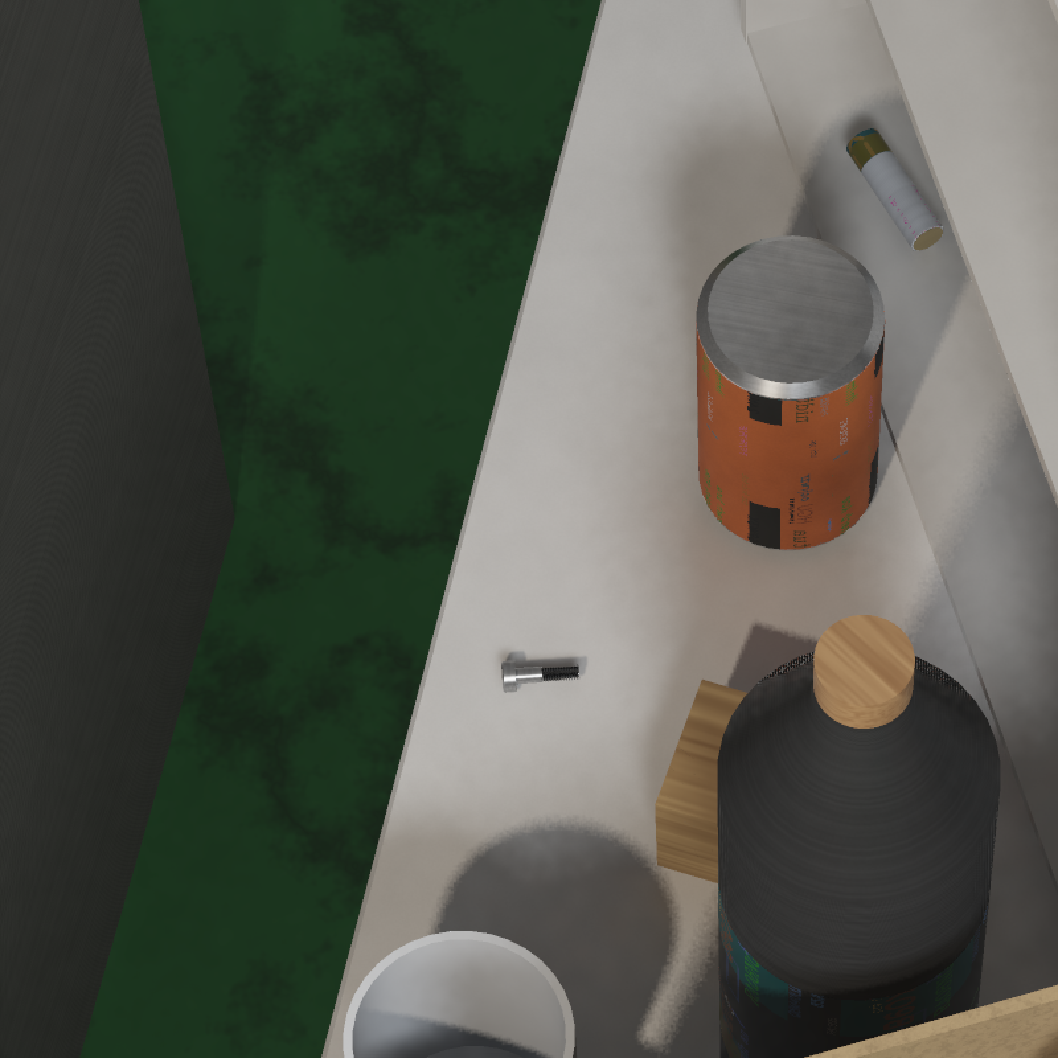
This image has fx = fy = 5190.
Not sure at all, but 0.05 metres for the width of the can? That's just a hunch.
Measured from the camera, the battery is 1.95 metres away.
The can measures 0.06 metres across.
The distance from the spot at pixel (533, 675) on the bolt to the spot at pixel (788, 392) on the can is 0.15 metres.
